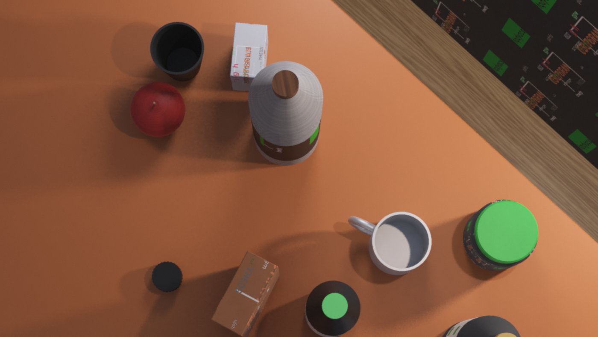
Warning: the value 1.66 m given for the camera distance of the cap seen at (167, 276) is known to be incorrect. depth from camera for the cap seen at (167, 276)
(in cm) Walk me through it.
Real size ≈ 4.1 cm
Edges: (156, 266), (178, 287)
Size in the image = √((178 − 156)² + (287 − 266)²) = 30 px
Focal length ≈ 1260 px
Distance = focal length × real size ÷ size in the image = 1260 × 4.1 ÷ 30 = 172.2 cm
